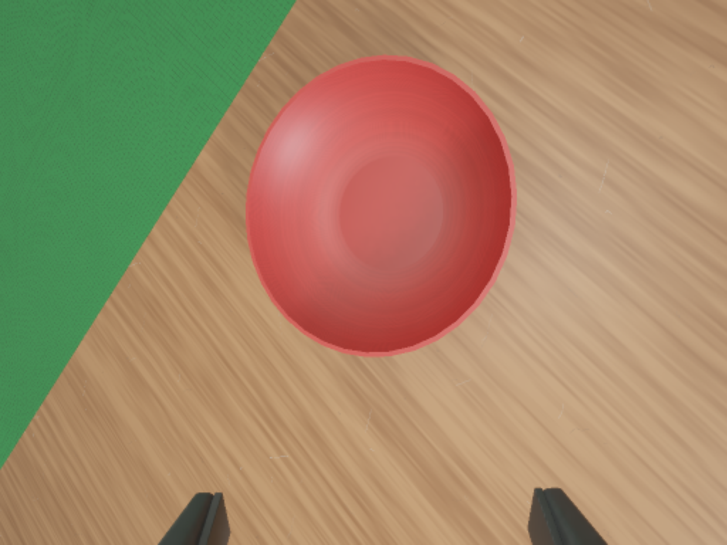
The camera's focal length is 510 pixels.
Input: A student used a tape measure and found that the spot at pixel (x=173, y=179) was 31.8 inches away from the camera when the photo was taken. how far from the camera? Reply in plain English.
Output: 31.8 inches.
